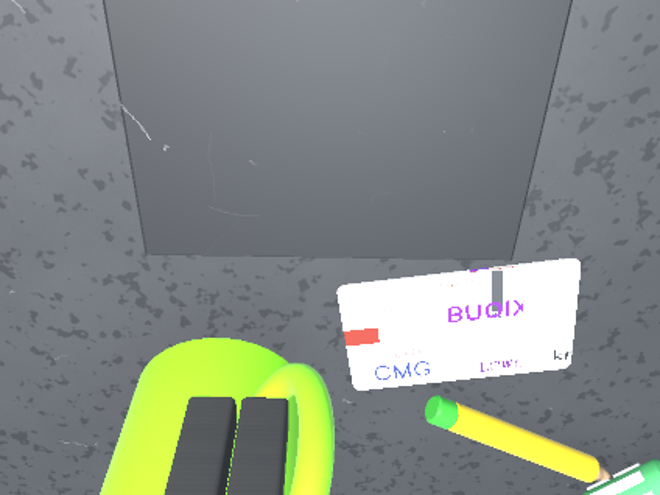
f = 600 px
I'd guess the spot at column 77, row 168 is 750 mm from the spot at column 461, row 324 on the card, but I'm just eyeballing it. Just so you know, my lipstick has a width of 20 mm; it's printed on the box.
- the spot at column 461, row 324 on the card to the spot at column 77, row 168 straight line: 144 mm
